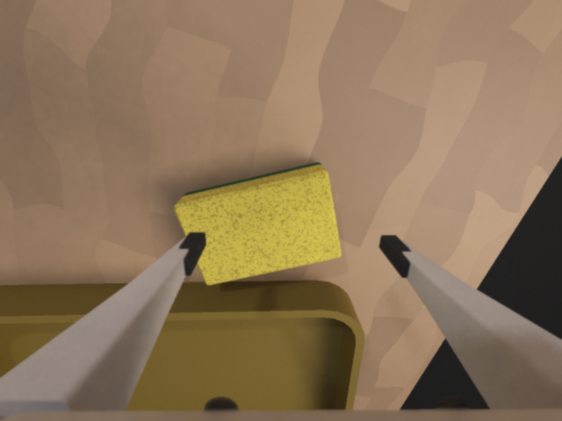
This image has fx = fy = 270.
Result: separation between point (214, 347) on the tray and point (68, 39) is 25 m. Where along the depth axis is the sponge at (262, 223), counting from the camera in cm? Looks like 17.2 cm.
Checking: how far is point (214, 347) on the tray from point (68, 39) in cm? Roughly 24.7 cm. The 25 m figure must have the wrong number or unit.
